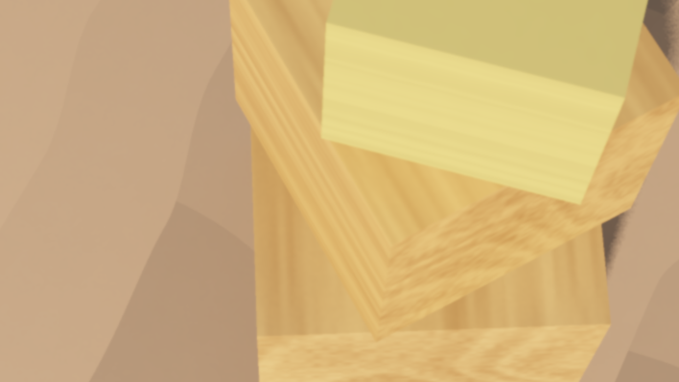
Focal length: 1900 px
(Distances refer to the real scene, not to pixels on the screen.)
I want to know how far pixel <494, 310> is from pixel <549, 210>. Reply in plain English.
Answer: Around 0.021 m.
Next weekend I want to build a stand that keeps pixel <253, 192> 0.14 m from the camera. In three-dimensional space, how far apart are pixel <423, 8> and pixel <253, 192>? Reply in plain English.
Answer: About 0.069 m apart.
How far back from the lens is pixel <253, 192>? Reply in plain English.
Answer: The depth is 0.244 m.
